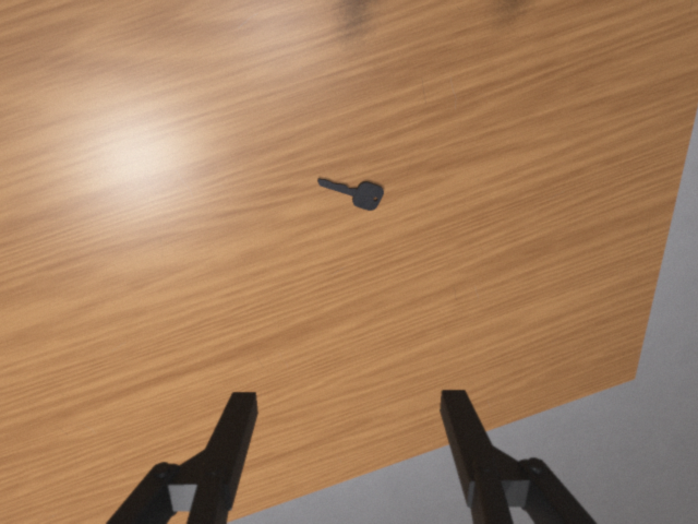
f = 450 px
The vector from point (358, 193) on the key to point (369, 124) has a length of 55 mm.
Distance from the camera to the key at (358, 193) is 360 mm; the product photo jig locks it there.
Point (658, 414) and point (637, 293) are 1998 mm apart.
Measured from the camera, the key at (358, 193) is 360 mm away.
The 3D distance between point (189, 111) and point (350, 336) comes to 261 mm.
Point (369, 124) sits 332 mm from the camera.
